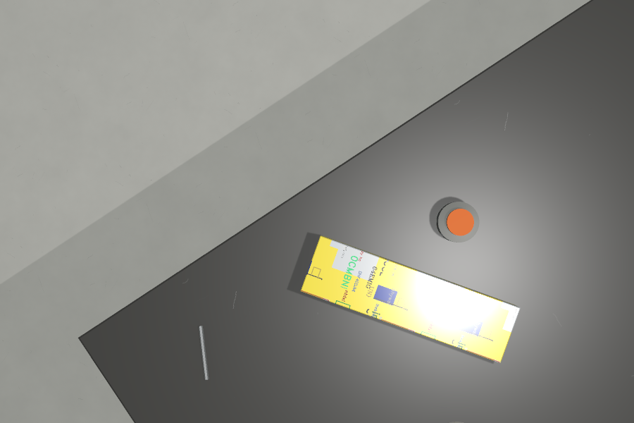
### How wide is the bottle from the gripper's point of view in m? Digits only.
0.05

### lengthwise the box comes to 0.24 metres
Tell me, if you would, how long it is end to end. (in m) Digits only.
0.24

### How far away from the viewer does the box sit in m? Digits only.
1.82

